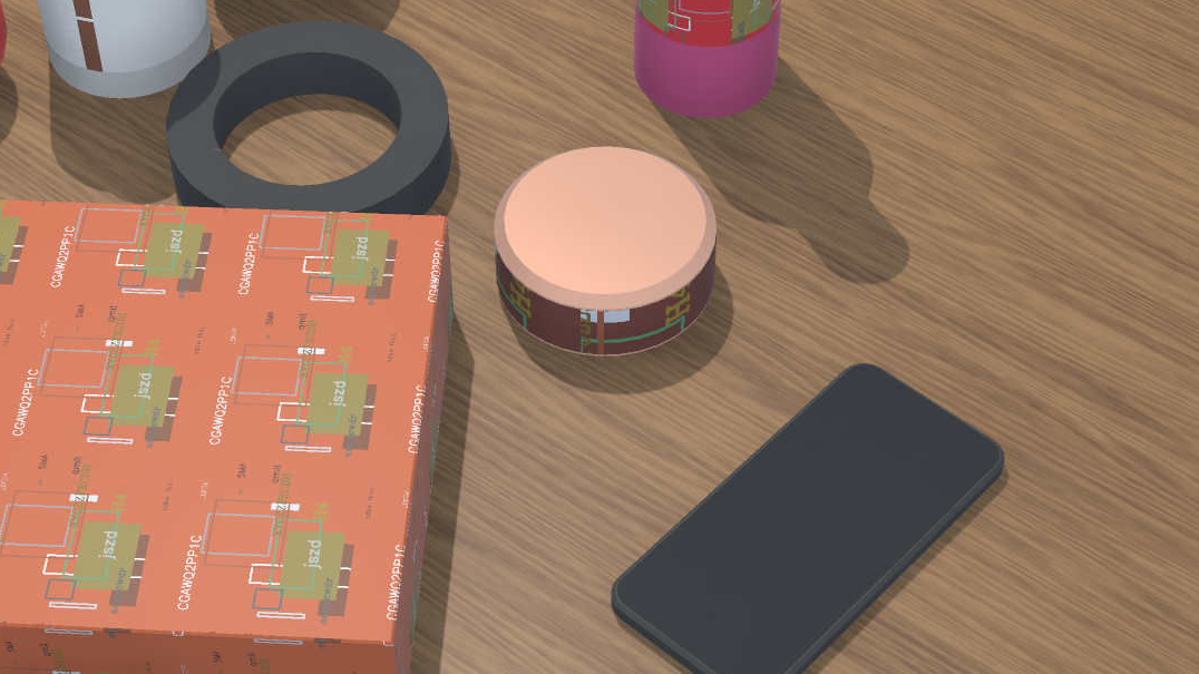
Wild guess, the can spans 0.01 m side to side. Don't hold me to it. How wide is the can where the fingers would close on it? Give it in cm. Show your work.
Depth ≈ 100.9 cm
Endpoints: (495, 251), (715, 251)
Apparent span = 715 - 495 = 220 px
Focal length ≈ 2670 px
Physical span = depth · apparent span / focal length = 100.9 · 220 / 2670 = 8.3 cm
